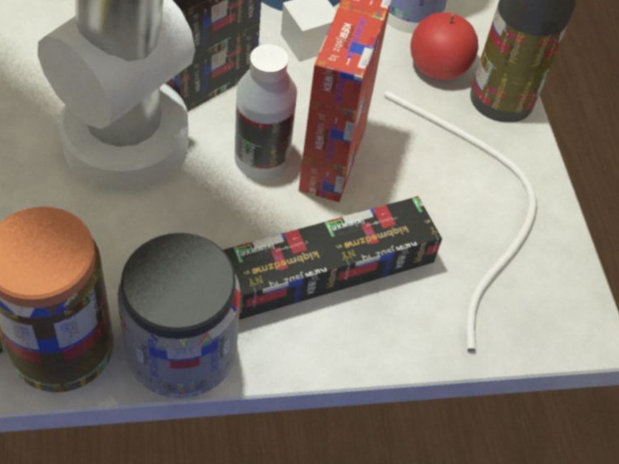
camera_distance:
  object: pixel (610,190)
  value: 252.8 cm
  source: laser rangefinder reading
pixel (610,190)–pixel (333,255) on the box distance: 176.8 cm
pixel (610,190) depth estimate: 252.8 cm
